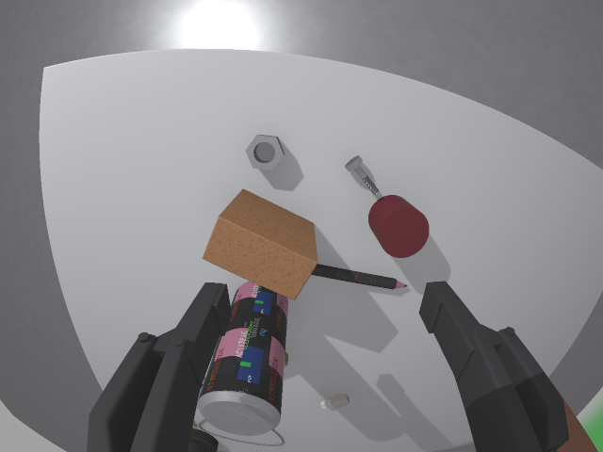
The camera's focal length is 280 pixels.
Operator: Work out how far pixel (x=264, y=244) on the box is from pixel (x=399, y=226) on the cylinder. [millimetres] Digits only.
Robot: 100
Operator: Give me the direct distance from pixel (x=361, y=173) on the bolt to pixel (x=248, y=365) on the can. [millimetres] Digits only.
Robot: 160
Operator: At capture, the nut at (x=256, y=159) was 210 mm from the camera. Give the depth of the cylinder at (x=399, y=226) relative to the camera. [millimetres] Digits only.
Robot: 200
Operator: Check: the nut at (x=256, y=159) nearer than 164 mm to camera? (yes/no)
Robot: no
